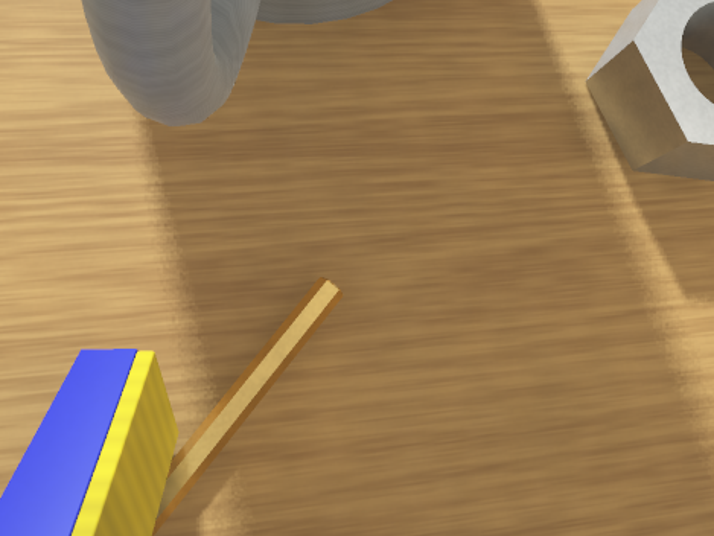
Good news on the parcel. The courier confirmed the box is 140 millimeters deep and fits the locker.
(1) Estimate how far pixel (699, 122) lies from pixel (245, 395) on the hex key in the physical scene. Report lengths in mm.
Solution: Somewhere around 83 millimeters.
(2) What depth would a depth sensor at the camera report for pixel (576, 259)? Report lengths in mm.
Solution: Pixel (576, 259) sits about 122 millimeters away.
